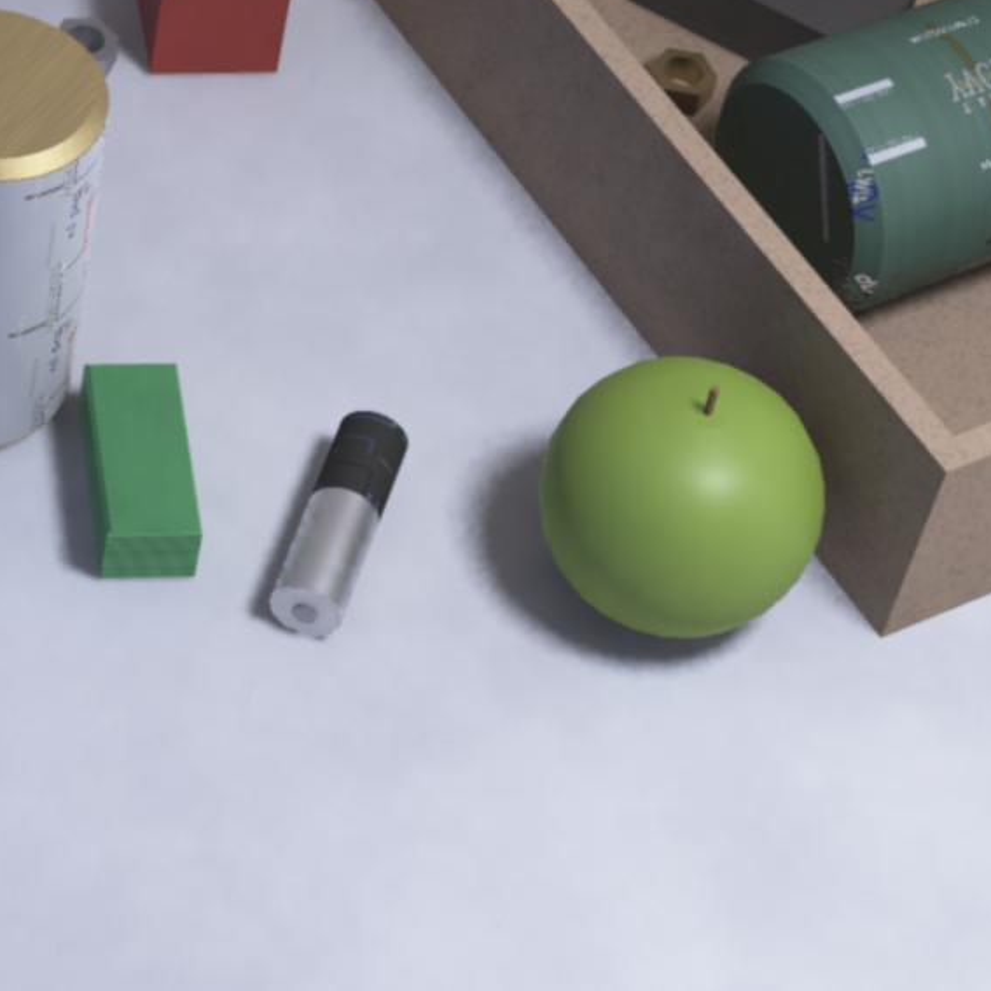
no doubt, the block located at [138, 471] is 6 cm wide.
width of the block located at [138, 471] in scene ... 6 cm
